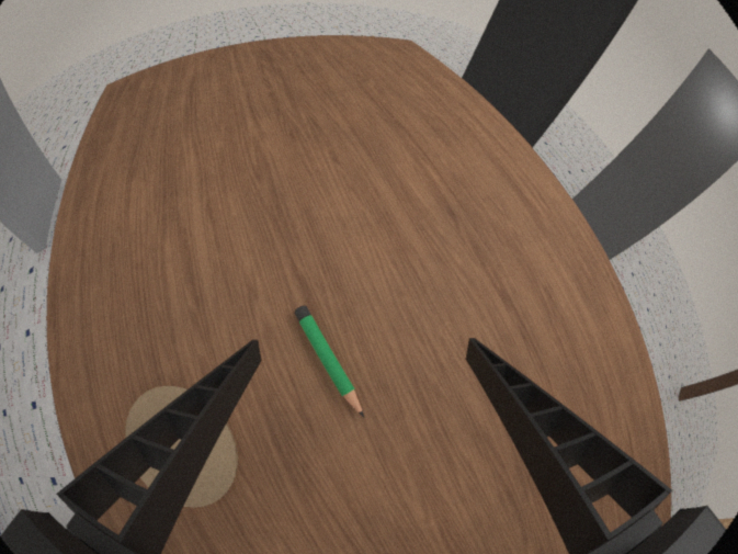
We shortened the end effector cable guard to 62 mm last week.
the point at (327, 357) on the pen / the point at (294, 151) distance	203 mm
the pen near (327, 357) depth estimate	177 mm
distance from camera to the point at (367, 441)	168 mm
